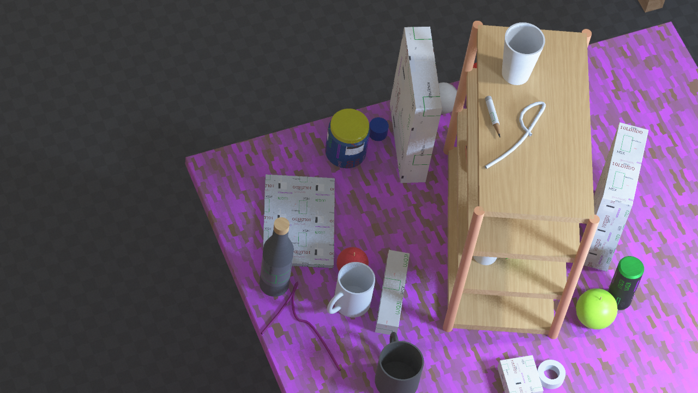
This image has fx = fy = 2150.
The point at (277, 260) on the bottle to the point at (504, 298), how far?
48 cm
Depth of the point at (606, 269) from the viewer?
442 cm
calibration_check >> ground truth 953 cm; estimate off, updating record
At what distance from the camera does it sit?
953 cm
